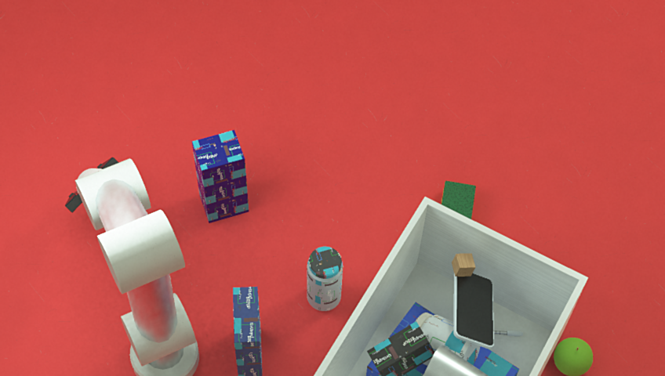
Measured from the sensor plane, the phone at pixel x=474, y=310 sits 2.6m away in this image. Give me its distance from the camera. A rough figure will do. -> 2.6m, as you mentioned.
